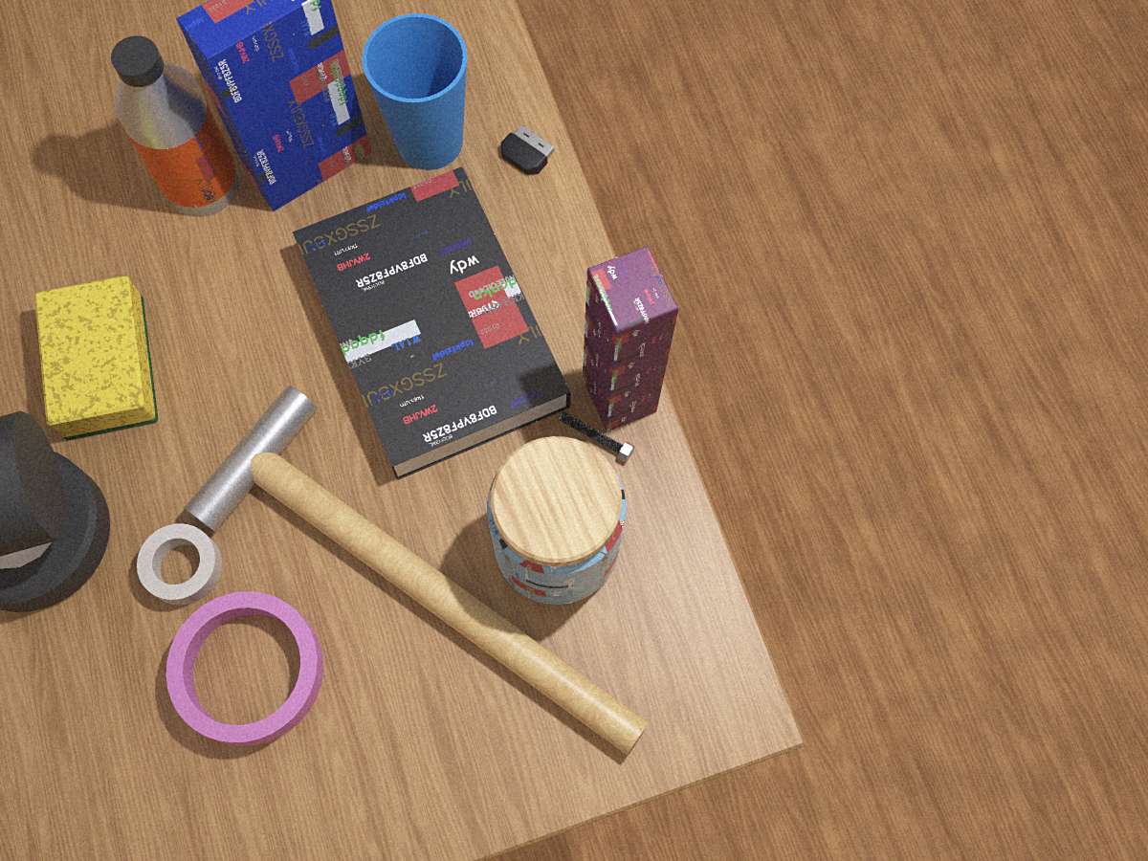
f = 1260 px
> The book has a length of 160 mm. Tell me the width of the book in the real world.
~108 mm
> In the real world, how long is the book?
160 mm
